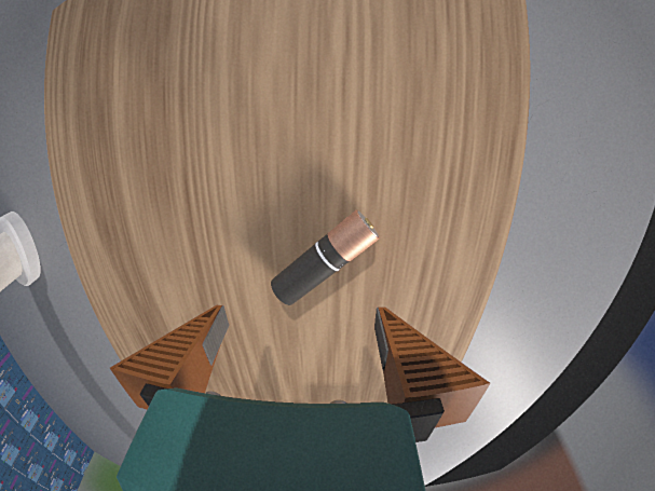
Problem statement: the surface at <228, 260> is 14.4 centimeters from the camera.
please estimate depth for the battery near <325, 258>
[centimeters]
12.4
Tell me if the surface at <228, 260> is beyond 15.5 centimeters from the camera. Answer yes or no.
no
